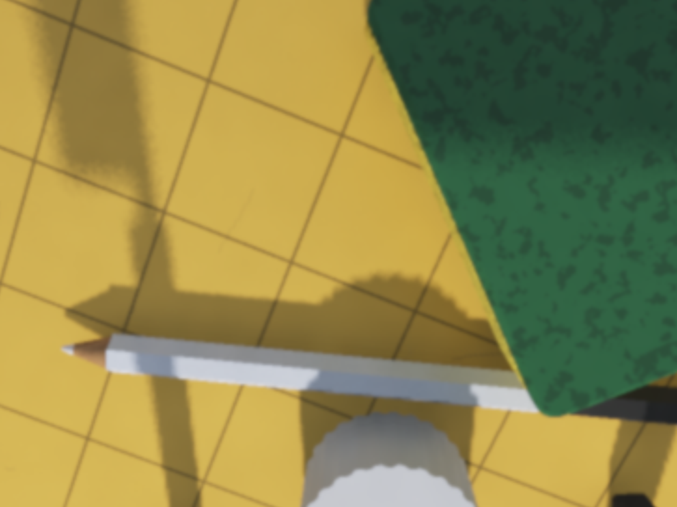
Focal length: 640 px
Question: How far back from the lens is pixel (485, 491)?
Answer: About 138 mm.

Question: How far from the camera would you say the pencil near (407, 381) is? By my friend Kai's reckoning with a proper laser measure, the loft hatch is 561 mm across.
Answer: About 124 mm.

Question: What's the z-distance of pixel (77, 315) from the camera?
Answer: About 131 mm.

